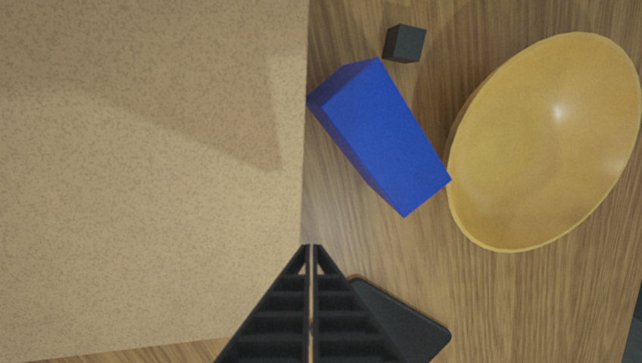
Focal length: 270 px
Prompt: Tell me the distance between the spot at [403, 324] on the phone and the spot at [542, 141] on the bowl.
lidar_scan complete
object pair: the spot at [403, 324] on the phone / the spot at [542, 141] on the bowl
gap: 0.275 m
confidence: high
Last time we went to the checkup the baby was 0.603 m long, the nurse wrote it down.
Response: The straight-line distance between the spot at [403, 324] on the phone and the spot at [542, 141] on the bowl is 0.275 m.

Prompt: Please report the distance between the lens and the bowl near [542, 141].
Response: The bowl near [542, 141] is at a depth of 0.308 m.

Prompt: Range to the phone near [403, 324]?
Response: The phone near [403, 324] has a depth from the camera of 0.354 m.

